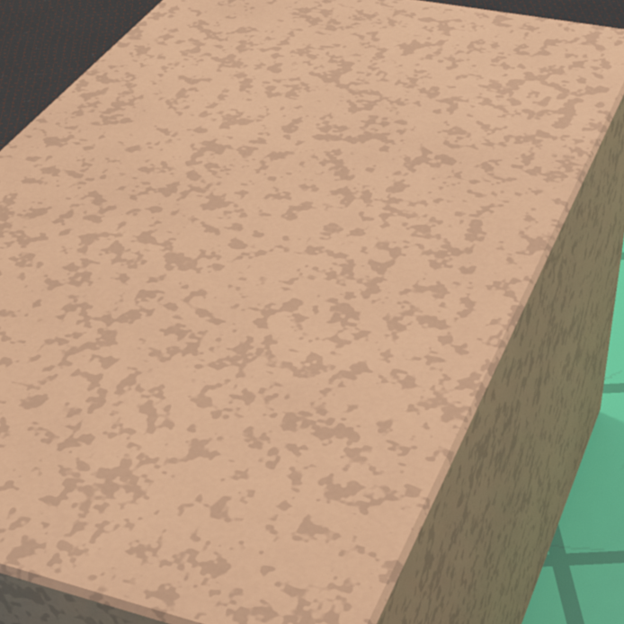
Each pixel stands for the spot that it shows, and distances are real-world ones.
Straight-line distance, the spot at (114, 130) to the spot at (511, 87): 3 inches.
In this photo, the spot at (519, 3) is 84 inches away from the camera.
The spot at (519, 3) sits 84 inches from the camera.
